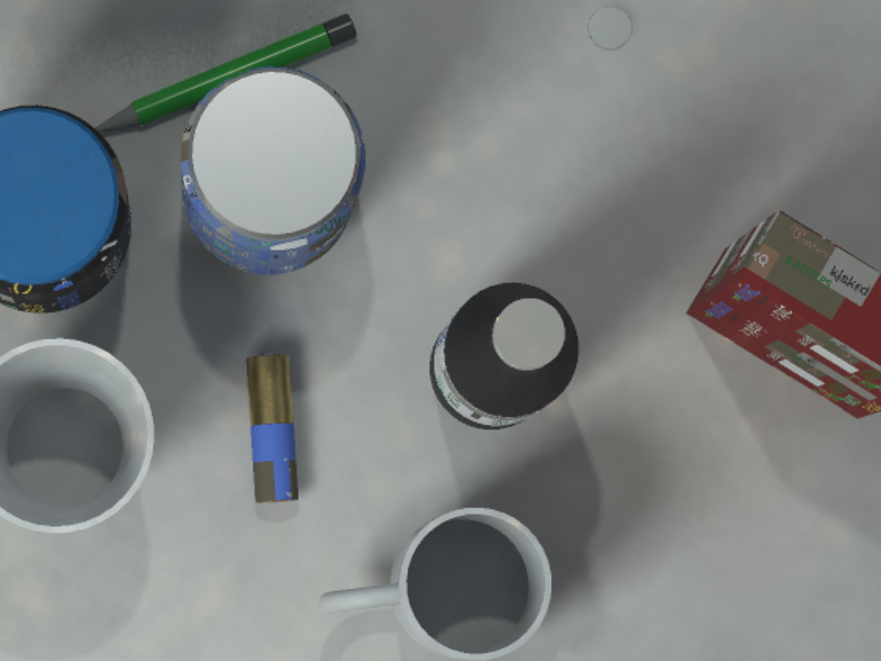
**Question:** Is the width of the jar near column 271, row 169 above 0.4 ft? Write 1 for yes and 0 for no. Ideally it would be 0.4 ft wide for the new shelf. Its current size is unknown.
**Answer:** 0

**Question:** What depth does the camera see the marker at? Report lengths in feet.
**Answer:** about 6.3 ft

